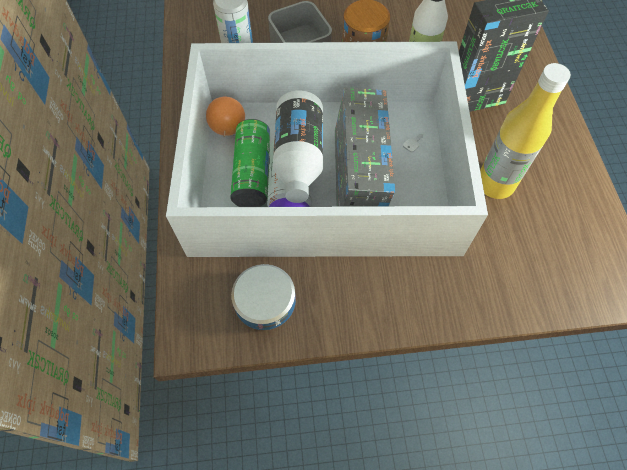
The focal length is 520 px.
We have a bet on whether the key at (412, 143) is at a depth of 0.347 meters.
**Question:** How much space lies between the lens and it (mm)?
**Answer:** approx. 840 millimeters

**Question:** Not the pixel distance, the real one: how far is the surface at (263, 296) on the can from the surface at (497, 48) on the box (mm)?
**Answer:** approx. 489 millimeters

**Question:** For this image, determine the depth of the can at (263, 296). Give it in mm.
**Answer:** approx. 689 millimeters

